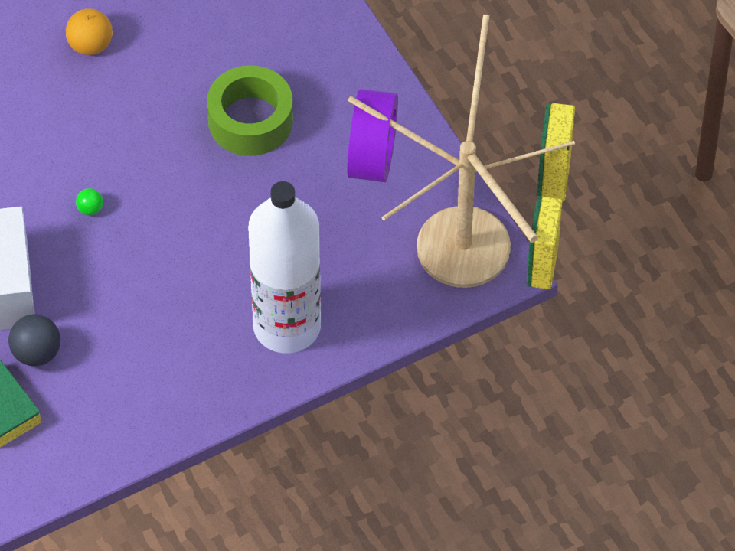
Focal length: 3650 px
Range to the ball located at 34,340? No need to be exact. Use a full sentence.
Along the camera's viewing axis, the ball located at 34,340 is 464 centimetres out.
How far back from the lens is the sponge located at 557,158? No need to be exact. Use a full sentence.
The camera is separated from the sponge located at 557,158 by 465 centimetres.
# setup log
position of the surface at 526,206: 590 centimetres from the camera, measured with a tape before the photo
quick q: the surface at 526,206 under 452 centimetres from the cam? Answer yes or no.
No
